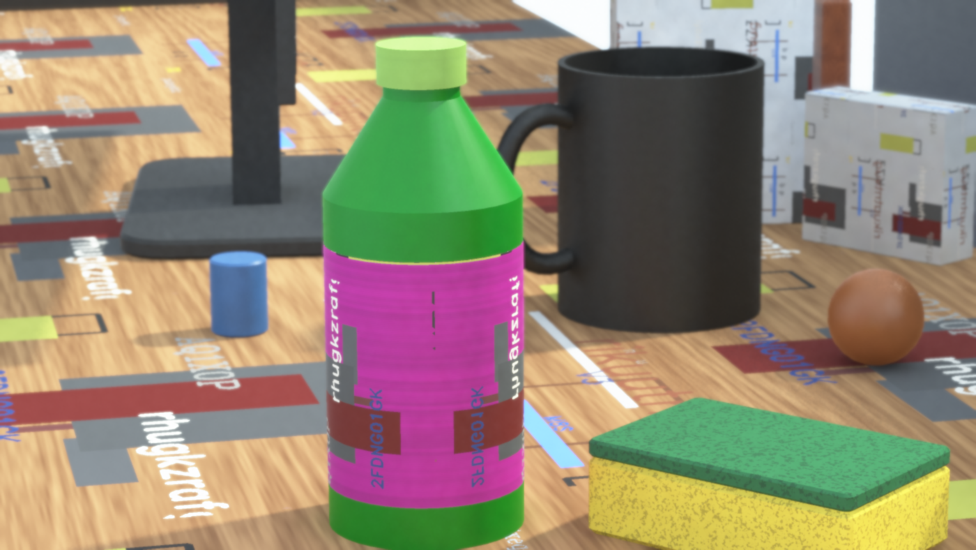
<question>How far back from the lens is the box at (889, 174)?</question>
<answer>Roughly 131 cm.</answer>
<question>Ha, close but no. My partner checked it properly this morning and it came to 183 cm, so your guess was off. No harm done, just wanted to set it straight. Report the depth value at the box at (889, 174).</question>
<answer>183 cm.</answer>
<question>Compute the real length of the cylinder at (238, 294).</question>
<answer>Roughly 5 cm.</answer>
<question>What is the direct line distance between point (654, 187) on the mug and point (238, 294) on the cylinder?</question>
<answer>Roughly 26 cm.</answer>
